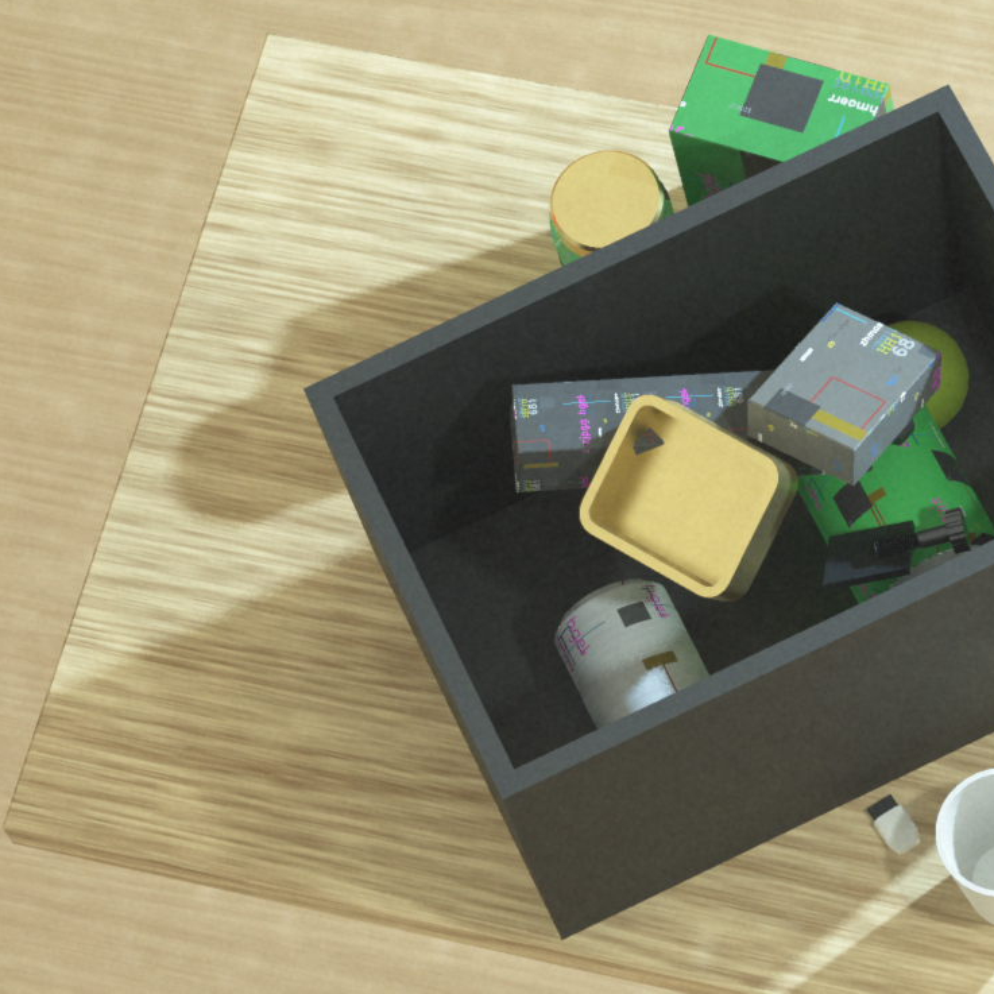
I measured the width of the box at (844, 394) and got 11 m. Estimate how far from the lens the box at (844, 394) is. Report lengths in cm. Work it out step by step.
11 m can't be right, so I'll go by the picture.
True size ≈ 9.1 cm
Opposite edges: (790, 455), (897, 332)
Size in pixels = √((897 − 790)² + (455 − 332)²) = 163 px
Focal length ≈ 5360 px
Depth = focal length × true size ÷ size in pixels = 5360 × 9.1 ÷ 163 = 299.2 cm
